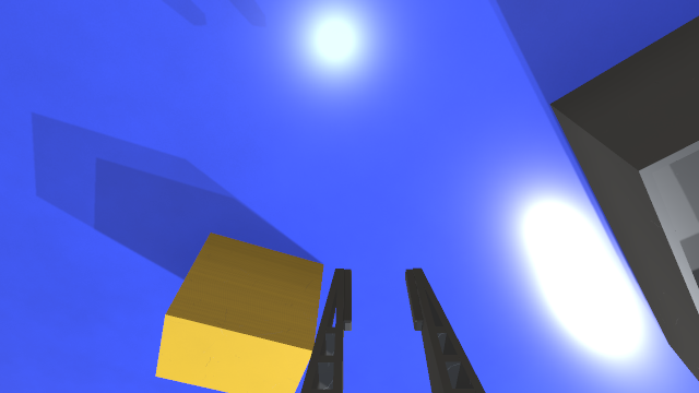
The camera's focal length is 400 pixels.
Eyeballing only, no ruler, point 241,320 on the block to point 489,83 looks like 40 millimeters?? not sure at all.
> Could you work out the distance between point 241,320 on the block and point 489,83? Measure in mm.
From point 241,320 on the block to point 489,83 it is 166 millimeters.
